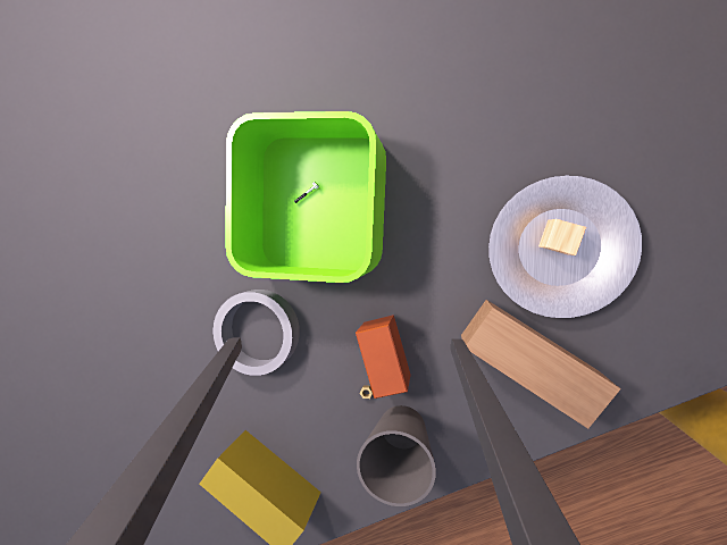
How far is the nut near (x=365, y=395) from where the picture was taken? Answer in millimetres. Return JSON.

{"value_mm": 444}

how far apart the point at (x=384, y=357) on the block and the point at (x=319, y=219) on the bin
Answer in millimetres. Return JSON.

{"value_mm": 168}

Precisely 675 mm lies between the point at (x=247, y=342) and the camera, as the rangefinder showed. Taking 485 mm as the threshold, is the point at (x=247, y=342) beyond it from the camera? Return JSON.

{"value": true}

